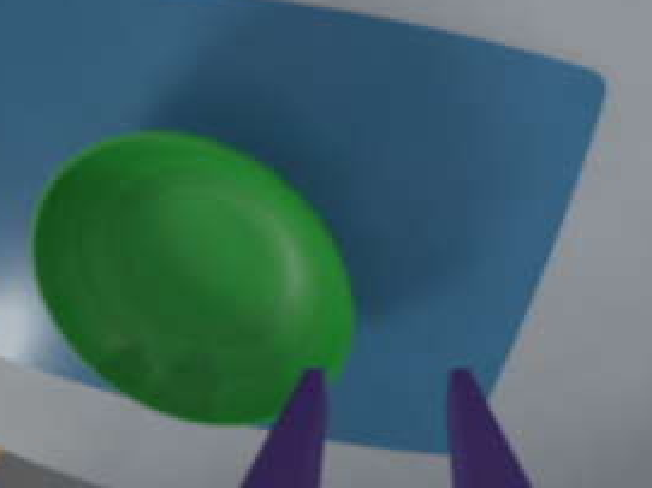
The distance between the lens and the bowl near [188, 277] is 10 in.
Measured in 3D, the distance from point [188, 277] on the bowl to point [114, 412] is 5.8 in.
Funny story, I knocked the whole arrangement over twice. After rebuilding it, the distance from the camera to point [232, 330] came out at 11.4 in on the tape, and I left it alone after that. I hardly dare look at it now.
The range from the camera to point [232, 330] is 11.4 in.
